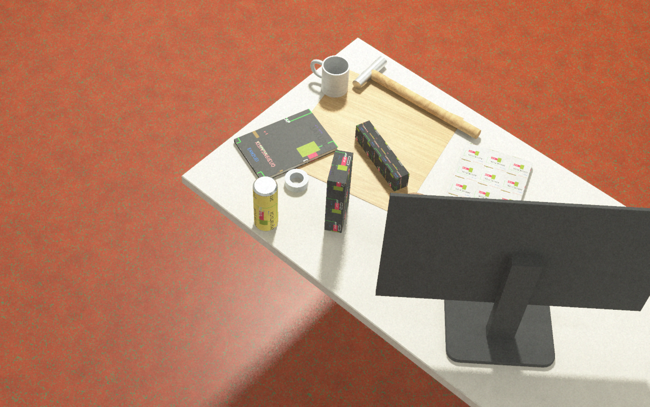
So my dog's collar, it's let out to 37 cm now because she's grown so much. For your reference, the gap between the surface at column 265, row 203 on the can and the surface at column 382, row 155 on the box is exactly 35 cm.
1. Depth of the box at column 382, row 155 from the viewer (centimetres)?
234
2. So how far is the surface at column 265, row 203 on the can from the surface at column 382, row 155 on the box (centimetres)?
35
